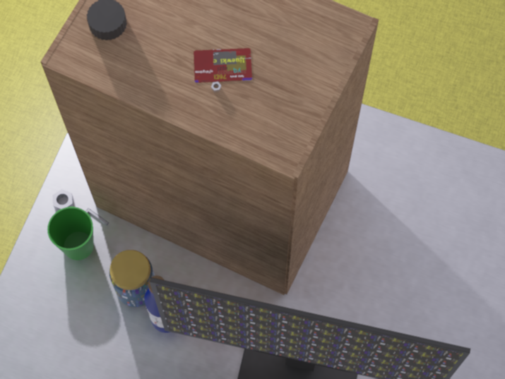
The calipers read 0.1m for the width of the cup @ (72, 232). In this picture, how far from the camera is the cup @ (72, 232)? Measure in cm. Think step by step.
Real size: about 10.0 cm, as given
Opposite edges: (55, 213), (92, 250)
Size in the image = sqrt((92 - 55)^2 + (250 - 213)^2) = 52 px
Focal length: about 1110 px
Depth = focal length * real size / size in the image = 1110 * 10.0 / 52 = 213.5 cm
